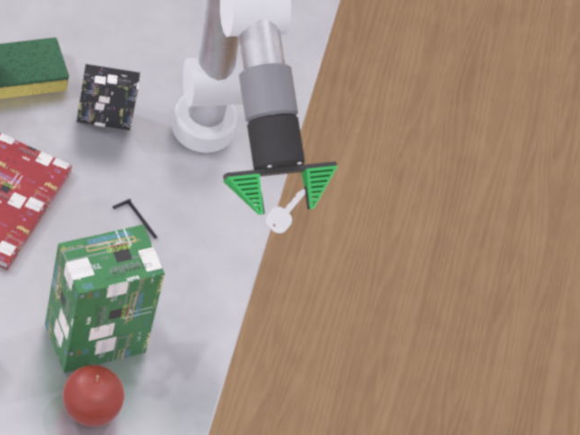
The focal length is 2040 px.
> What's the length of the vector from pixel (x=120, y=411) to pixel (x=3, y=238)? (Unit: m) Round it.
Around 0.3 metres, point to point.
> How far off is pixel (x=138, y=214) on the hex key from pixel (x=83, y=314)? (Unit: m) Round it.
roughly 0.3 metres
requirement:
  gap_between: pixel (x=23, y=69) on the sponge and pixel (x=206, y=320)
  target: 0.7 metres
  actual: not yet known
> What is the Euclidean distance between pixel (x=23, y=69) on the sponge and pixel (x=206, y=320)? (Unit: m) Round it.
Straight line: 0.4 metres.
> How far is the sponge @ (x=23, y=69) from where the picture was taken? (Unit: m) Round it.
Close to 2.6 metres.
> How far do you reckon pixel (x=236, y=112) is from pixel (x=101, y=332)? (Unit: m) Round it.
roughly 0.4 metres
